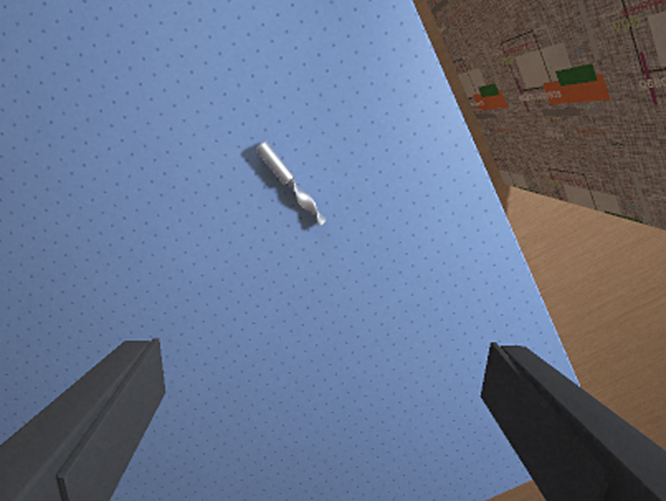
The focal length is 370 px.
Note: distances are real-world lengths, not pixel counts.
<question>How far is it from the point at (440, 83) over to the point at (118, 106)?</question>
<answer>265 mm</answer>
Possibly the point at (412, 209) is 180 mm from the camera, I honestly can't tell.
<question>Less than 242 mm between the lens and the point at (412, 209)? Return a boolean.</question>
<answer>false</answer>
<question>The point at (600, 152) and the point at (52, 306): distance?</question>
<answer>921 mm</answer>
